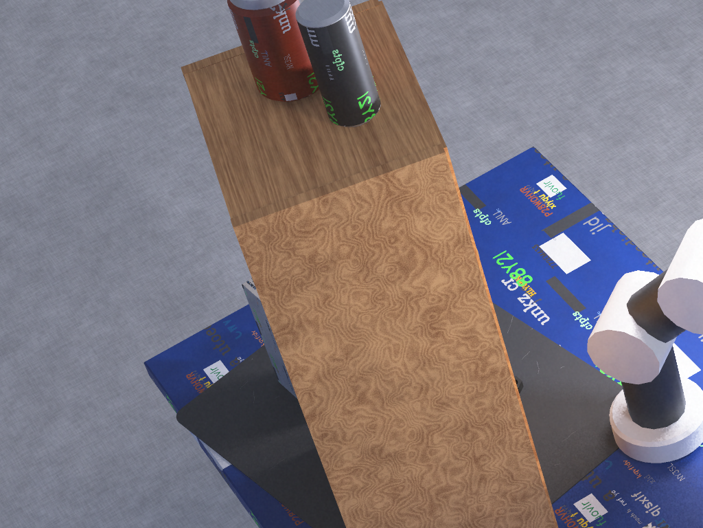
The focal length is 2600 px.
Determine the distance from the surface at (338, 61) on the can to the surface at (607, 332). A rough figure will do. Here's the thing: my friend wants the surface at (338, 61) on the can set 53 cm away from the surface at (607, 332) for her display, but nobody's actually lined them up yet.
50 cm
